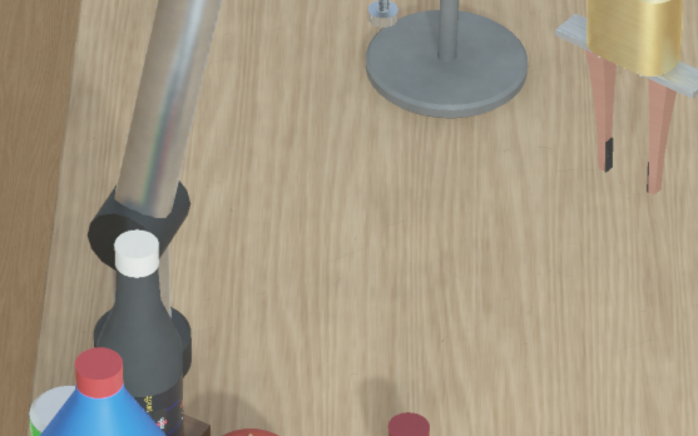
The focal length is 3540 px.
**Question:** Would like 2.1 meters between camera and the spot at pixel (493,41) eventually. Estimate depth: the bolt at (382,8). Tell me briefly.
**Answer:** The bolt at (382,8) sits about 2.76 meters away.

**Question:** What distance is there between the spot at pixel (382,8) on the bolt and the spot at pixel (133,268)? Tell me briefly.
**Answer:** Straight line: 0.43 meters.

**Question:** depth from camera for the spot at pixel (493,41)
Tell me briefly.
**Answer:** Approximately 2.97 meters.

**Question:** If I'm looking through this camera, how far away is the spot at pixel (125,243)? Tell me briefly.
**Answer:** It's about 2.43 meters away.

